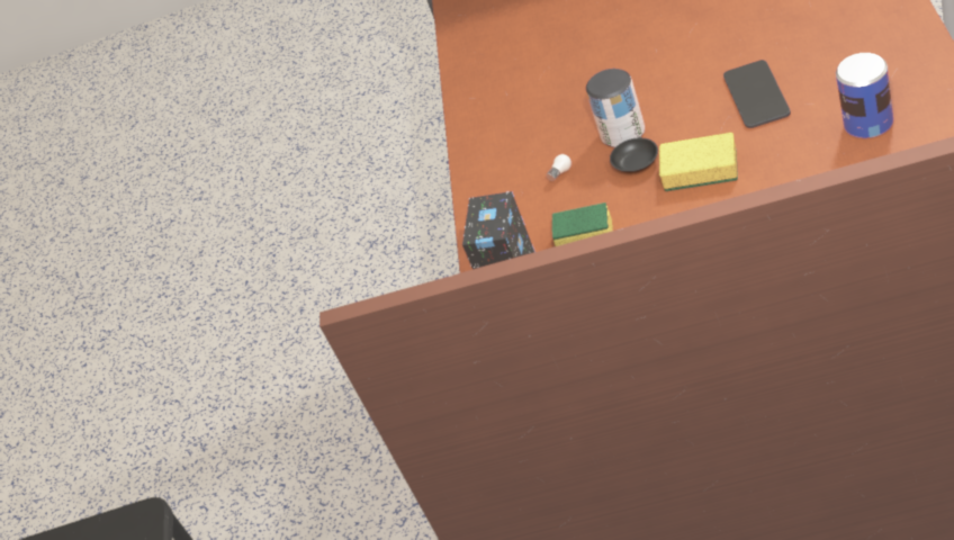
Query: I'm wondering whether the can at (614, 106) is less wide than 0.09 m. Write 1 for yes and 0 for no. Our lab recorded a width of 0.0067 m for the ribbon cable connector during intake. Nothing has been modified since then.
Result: 1
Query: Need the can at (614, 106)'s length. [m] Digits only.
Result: 0.12
